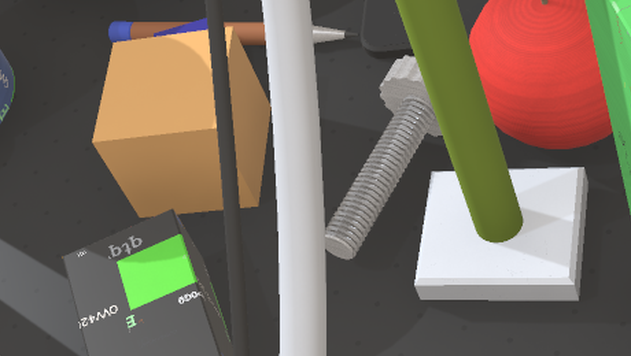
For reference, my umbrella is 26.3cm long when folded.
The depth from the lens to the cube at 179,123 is 62.8cm.
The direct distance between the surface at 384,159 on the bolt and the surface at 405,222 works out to 3cm.
